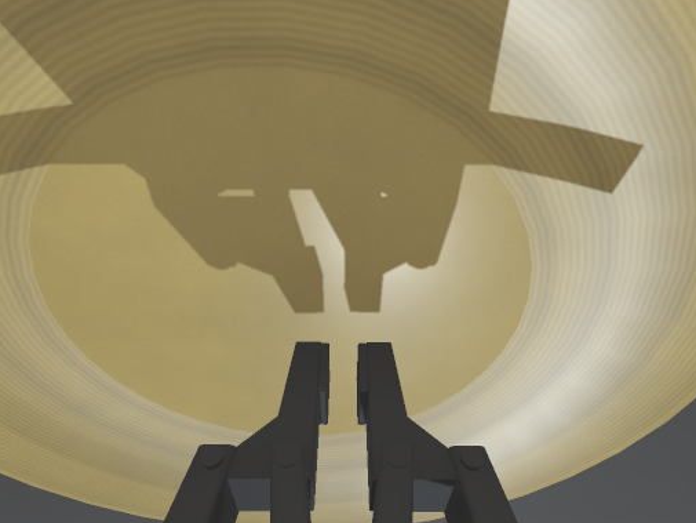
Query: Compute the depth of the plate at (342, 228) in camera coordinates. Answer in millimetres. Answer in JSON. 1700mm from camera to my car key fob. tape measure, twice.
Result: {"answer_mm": 107}
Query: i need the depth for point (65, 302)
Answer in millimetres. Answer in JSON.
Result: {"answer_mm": 123}
